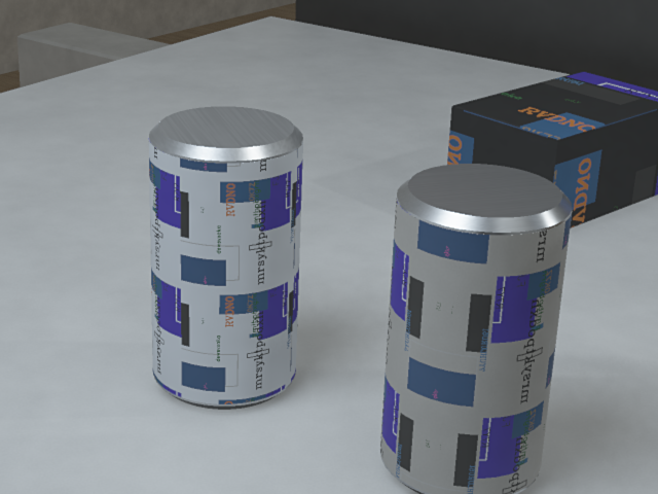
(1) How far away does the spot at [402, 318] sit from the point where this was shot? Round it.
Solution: Roughly 0.49 m.
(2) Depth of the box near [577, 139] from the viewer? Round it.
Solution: It's roughly 0.76 m from the lens.
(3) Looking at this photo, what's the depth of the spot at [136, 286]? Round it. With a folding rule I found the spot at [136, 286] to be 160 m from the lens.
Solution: It looks closer to 0.68 m, so I'd double-check that 160 m.
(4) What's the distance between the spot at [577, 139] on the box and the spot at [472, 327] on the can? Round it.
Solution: They're about 0.31 m apart.
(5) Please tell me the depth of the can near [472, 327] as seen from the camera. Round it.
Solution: Depth: 0.47 m.
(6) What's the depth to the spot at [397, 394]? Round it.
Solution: It's about 0.5 m away.
